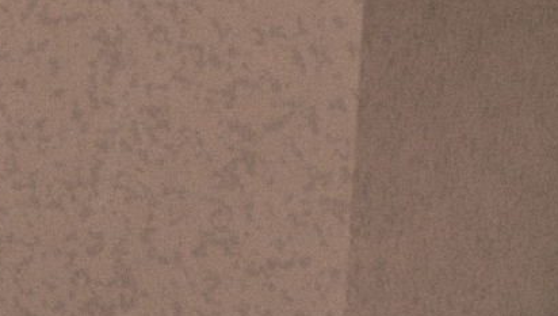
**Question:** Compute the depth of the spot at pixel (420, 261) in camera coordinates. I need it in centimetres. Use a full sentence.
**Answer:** Measured from the camera, the spot at pixel (420, 261) is 25.7 cm away.

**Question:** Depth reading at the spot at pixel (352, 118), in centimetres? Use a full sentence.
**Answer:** The scene depth at the spot at pixel (352, 118) is 21.7 cm.

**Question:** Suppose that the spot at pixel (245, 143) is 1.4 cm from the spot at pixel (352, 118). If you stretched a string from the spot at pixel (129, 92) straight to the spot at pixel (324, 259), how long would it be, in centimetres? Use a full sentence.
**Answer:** The segment joining the spot at pixel (129, 92) and the spot at pixel (324, 259) has a length of 3.2 cm.

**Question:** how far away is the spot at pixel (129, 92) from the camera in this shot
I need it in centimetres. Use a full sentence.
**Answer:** The range from the camera to the spot at pixel (129, 92) is 22.5 cm.

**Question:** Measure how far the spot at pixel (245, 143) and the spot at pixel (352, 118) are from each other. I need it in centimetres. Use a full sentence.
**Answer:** In the real scene, the spot at pixel (245, 143) and the spot at pixel (352, 118) are separated by 1.4 cm, point to point.

